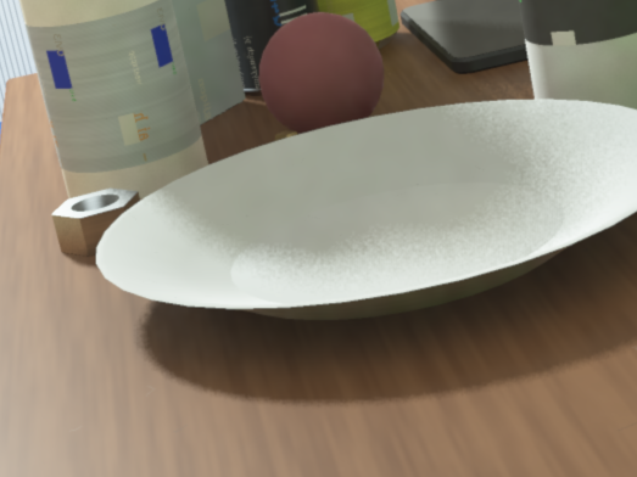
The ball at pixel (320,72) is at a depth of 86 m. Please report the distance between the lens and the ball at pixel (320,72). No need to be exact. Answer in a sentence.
I think there's been a mix-up: it looks like 86 centimeters, not 86 m.
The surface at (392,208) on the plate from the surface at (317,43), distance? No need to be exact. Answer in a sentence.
It comes to 13 centimeters.
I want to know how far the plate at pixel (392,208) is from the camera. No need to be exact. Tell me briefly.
Looks like 77 centimeters.
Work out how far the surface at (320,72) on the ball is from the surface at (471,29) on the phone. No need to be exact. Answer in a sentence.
It comes to 17 centimeters.
